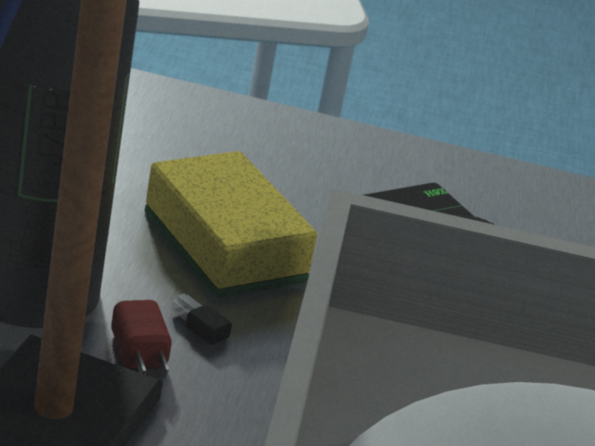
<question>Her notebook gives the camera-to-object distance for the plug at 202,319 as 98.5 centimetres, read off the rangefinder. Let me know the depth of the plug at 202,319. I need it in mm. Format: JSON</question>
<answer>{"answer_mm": 985}</answer>
